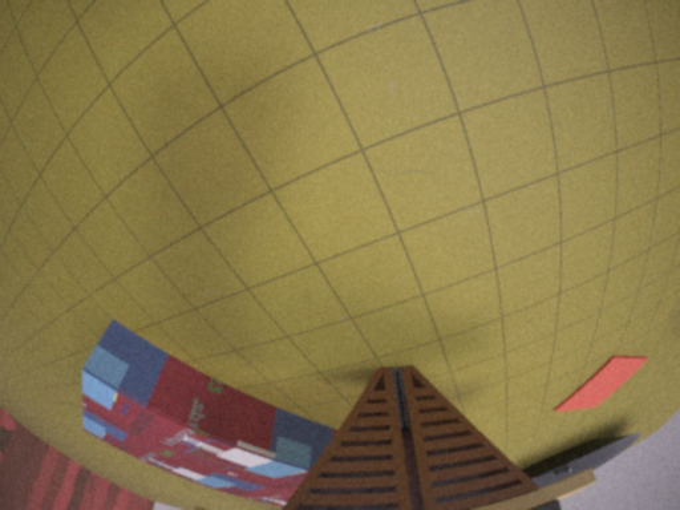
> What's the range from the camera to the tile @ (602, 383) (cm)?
13
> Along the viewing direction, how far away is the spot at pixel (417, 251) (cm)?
8.1
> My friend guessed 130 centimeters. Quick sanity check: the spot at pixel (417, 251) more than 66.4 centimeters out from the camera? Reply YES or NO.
NO.
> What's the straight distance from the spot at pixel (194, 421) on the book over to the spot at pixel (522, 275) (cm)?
13
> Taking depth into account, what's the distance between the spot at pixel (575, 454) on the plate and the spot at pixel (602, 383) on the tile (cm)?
14.5
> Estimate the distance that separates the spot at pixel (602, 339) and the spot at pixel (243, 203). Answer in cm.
16.2
